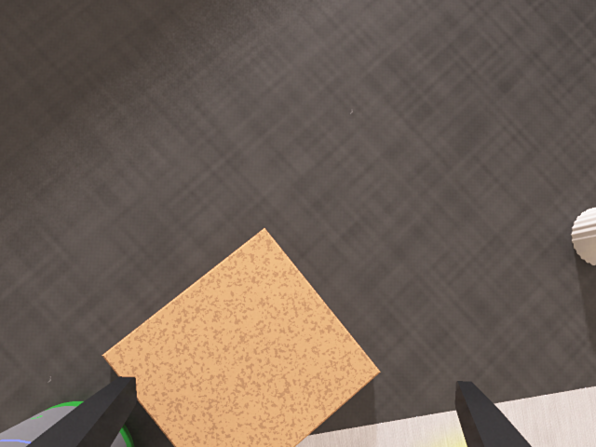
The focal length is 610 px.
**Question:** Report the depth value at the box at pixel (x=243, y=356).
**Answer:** 30.7 cm

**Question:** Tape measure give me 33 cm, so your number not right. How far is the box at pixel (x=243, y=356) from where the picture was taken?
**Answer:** 33 cm

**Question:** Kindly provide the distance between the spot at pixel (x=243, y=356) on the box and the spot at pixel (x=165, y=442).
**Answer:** 6.9 cm

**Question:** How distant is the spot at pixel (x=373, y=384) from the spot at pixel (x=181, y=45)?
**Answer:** 23.3 cm

